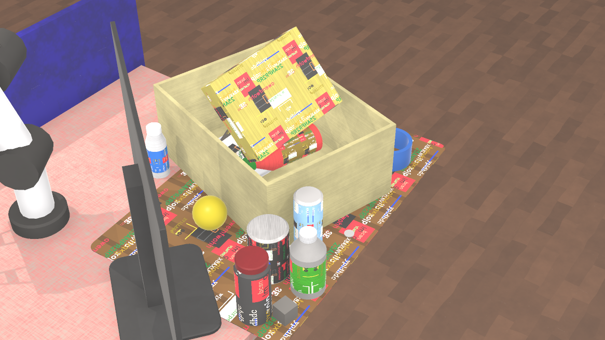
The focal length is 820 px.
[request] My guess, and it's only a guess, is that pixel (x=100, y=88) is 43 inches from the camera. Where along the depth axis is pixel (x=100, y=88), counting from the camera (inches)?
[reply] 77 inches
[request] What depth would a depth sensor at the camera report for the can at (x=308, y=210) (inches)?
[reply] 56 inches
